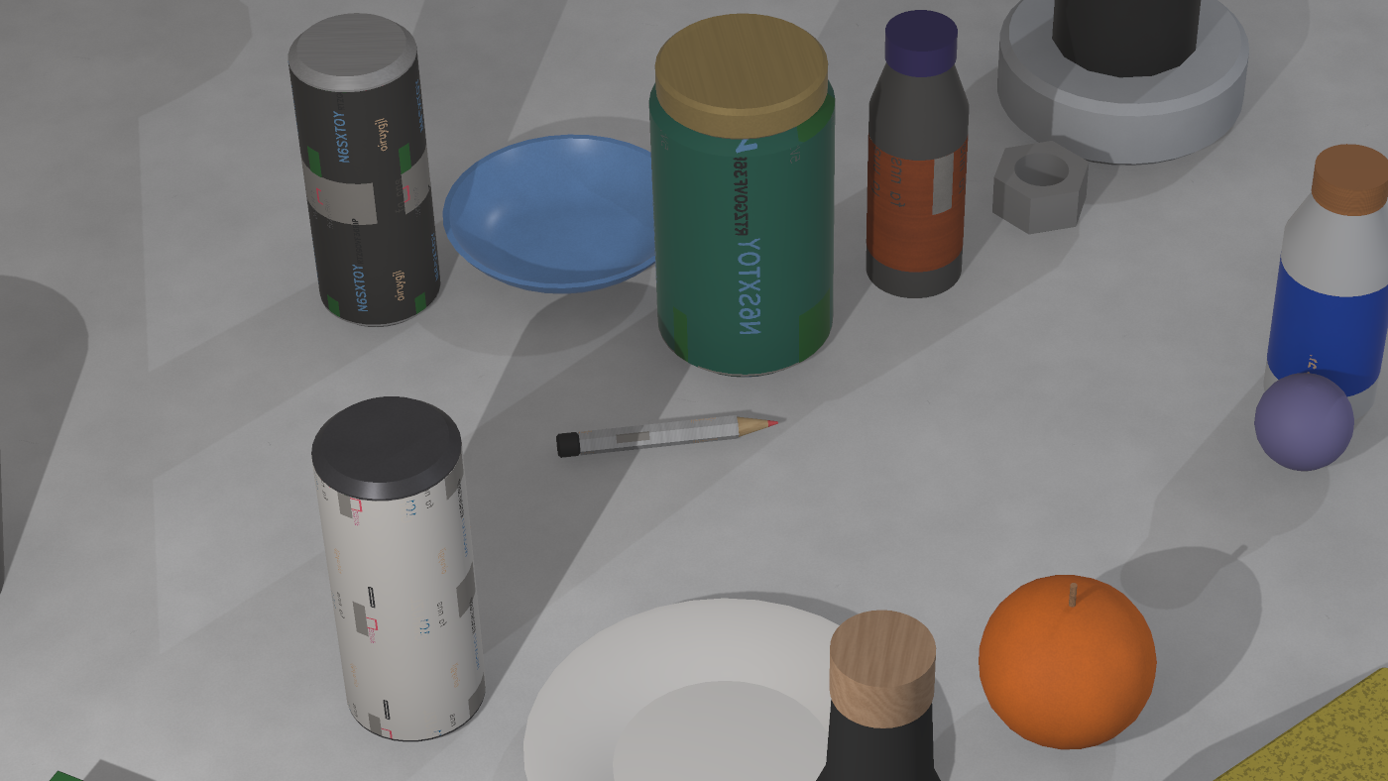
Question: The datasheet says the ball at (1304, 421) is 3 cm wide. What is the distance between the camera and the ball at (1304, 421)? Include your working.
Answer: Physical size = 3.0 cm (given)
Edges: (1269, 456), (1339, 387)
Apparent size = √((1339 − 1269)² + (456 − 387)²) = 98 px
Focal length ≈ 3050 px
Depth = focal length × physical size ÷ apparent size = 3050 × 3.0 ÷ 98 = 93.4 cm
